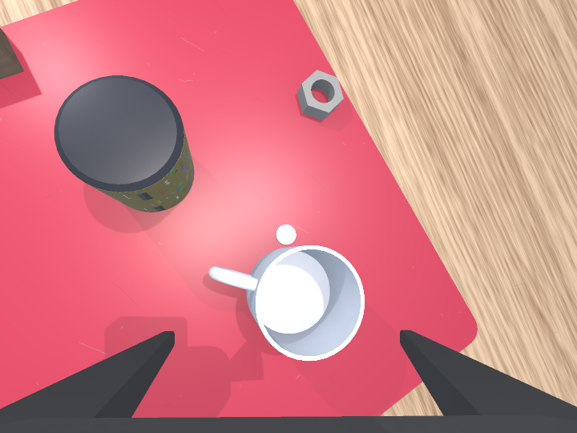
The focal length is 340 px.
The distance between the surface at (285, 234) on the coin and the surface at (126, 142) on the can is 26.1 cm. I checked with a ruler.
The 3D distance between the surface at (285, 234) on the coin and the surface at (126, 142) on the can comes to 26.1 cm.
